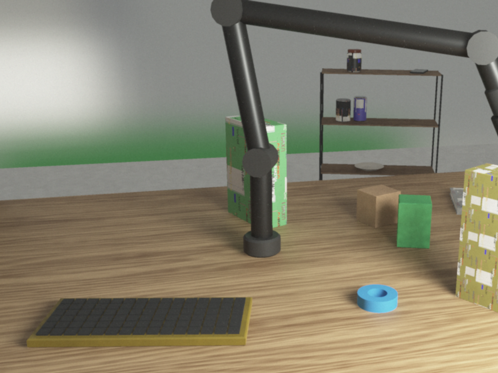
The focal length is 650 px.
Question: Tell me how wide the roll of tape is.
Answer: 6.3 centimetres

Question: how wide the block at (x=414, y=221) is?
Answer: 6.5 centimetres

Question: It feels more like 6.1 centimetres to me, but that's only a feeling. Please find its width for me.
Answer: 6.5 centimetres

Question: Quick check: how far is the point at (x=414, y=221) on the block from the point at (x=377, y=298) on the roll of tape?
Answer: 28.4 centimetres

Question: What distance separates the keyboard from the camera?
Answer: 93.6 centimetres

